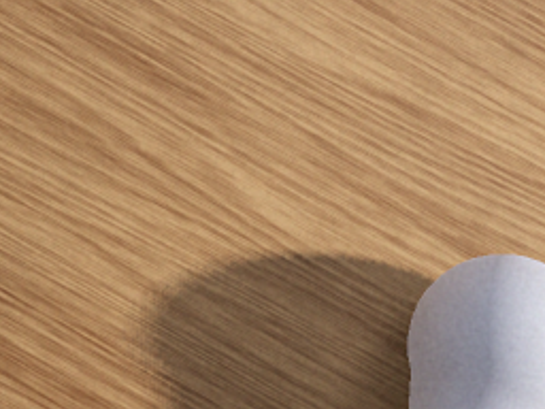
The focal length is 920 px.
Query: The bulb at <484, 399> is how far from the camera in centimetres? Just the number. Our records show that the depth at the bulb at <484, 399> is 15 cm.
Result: 15
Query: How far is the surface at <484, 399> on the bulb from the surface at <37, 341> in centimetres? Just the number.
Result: 8.1
